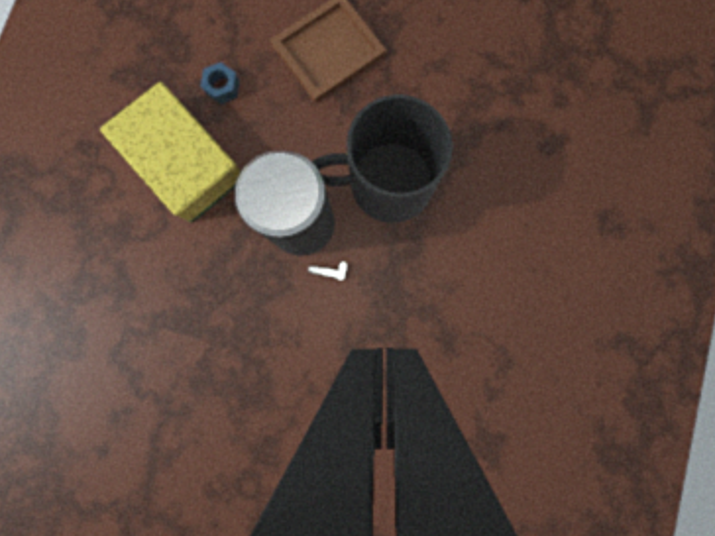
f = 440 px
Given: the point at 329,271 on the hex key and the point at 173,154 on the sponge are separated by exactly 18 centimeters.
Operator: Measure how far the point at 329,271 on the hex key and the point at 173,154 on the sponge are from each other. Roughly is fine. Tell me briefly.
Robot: I get 18 centimeters.
